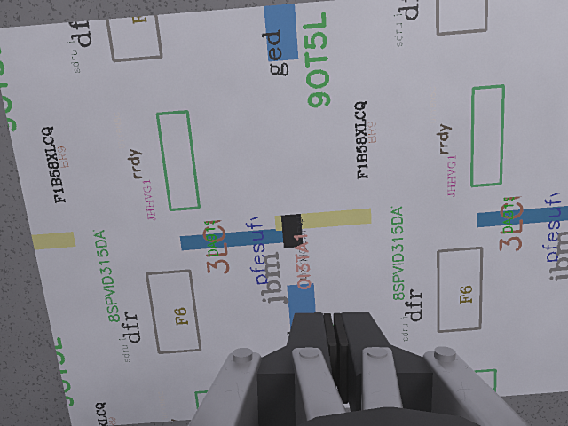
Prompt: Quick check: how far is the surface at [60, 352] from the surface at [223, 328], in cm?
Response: 8.8 centimeters.

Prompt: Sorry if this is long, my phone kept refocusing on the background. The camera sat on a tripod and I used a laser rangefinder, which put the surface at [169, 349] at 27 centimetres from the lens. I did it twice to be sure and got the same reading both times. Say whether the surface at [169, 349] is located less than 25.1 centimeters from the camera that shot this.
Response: Nope.

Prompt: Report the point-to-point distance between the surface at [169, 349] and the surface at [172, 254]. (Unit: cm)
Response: 5.9 centimeters.

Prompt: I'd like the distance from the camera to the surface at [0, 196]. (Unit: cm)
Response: 24.9 centimeters.

